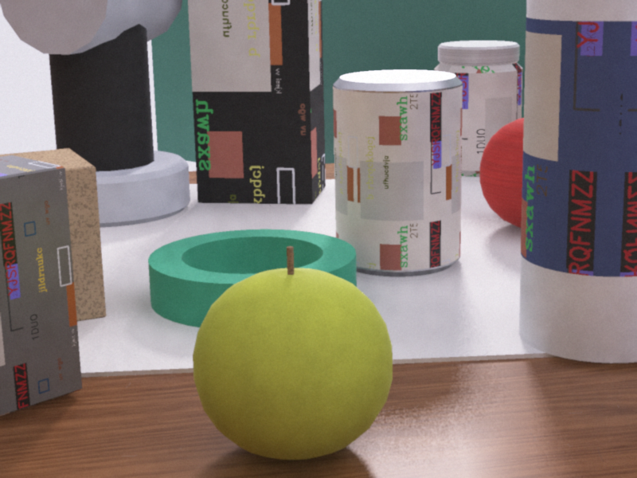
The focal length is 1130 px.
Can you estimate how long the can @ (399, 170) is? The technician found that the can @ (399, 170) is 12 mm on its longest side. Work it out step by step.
12 mm can't be right, so I'll go by the picture.
Depth ~ 64.7 cm
Edge pixels: (397, 70), (397, 276)
Apparent size = 276 - 70 = 206 px
Real size = depth * apparent size / focal length = 64.7 * 206 / 1130 = 11.8 cm
